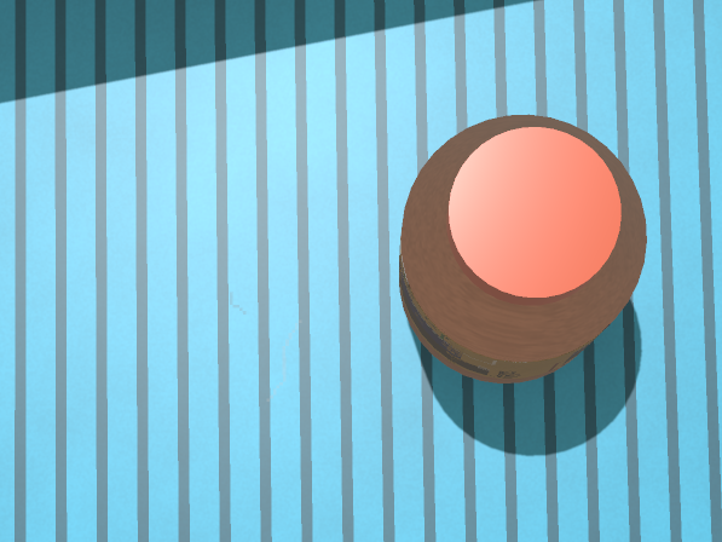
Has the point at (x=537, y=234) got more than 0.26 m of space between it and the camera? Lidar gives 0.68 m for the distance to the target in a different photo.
Yes.

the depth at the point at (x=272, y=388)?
About 0.49 m.

